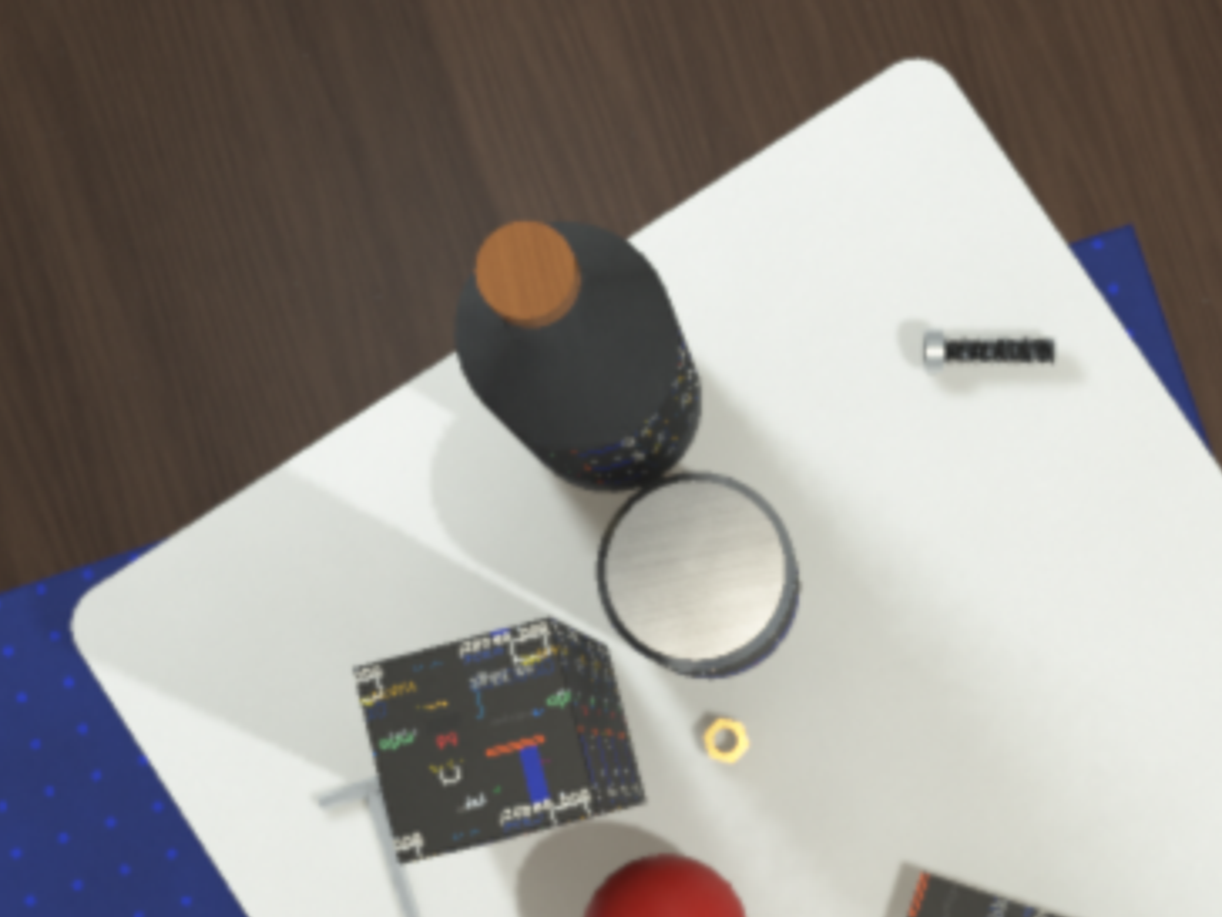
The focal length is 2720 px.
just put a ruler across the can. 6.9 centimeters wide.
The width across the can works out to 6.9 centimeters.
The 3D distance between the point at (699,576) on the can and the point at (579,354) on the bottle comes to 13.4 centimeters.
